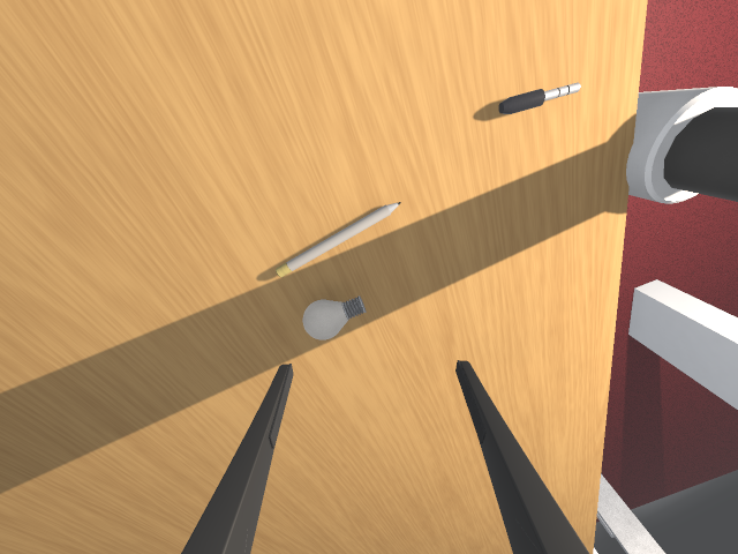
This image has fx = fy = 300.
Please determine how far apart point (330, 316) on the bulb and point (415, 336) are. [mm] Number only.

110

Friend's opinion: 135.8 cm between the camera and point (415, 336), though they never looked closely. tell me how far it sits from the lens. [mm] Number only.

318

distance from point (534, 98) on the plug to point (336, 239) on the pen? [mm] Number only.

177

